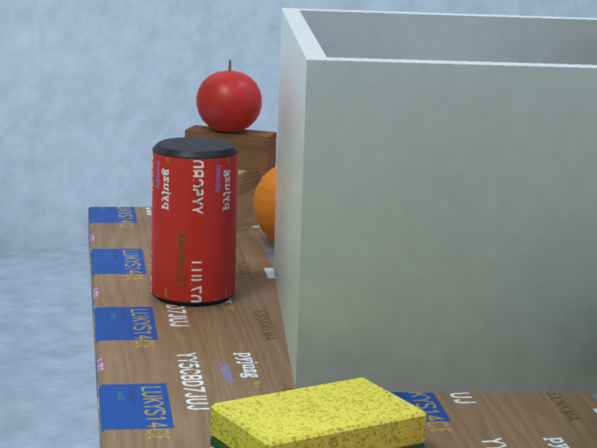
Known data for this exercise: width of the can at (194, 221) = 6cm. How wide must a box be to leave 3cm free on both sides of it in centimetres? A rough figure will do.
Going by the figure you gave, it's 12cm.
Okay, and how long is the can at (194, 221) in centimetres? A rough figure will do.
12cm.
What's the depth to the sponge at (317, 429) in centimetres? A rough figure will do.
Depth: 84cm.
